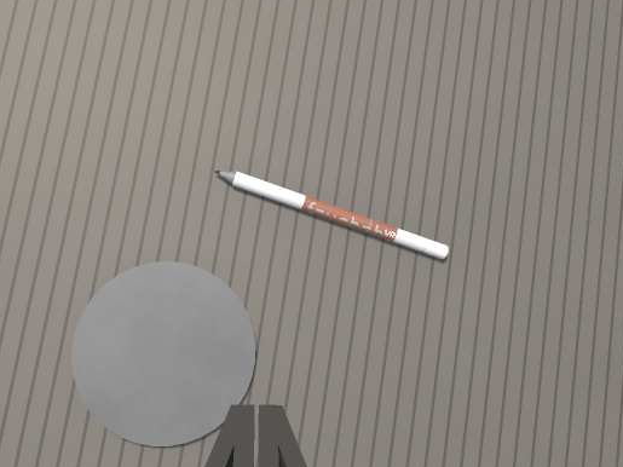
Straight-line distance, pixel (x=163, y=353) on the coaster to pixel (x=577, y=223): 23 cm.
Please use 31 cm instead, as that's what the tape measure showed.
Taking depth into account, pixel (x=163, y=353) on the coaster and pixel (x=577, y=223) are 31 cm apart.
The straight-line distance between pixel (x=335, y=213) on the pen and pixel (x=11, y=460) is 26 cm.
